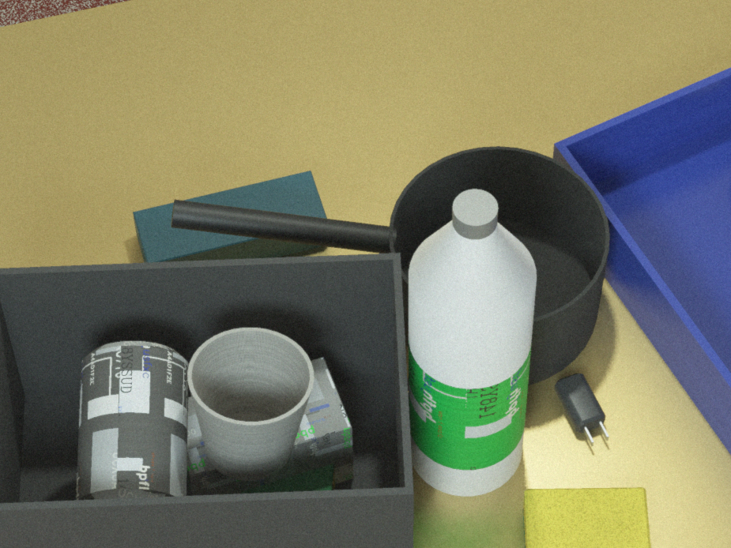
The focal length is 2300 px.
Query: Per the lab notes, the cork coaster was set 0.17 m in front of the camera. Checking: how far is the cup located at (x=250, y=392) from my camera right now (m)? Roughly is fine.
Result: 1.7
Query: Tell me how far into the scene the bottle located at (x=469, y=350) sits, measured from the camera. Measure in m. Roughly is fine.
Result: 1.6
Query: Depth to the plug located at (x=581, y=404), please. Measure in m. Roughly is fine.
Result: 1.8
